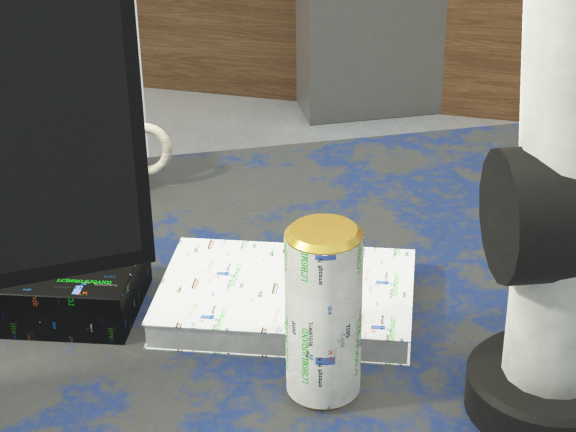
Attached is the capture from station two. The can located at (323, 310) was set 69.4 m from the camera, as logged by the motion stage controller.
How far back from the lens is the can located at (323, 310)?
I think there's been a mix-up: it looks like 69.4 cm, not 69.4 m.
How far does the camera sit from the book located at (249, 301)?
Looks like 82.5 cm.
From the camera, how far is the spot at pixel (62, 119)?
Roughly 66.6 cm from the viewpoint.
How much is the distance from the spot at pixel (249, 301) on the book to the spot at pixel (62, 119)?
Just about 23.4 cm.
